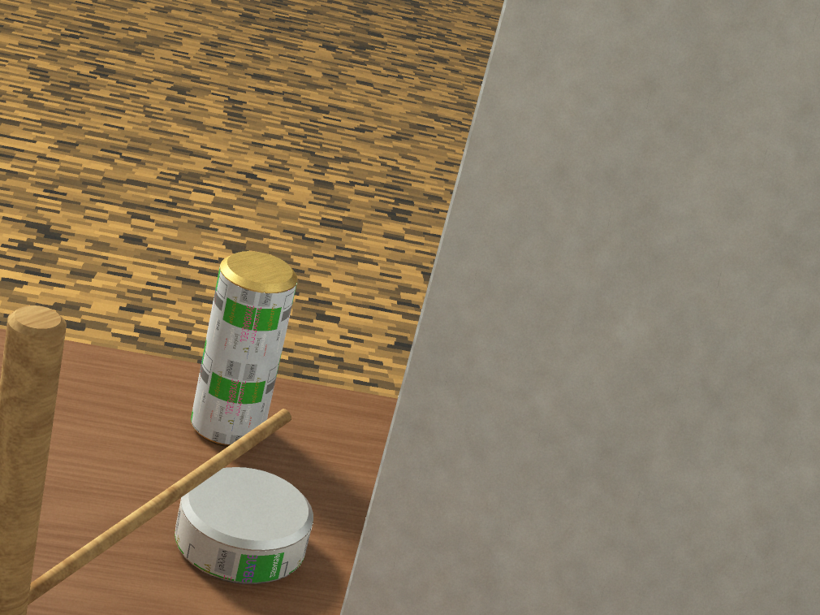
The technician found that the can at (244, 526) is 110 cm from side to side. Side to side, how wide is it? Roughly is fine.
That 110 cm doesn't fit this picture. I'd estimate 8 cm.
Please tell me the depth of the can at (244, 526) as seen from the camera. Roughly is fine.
The can at (244, 526) sits about 96 cm away.
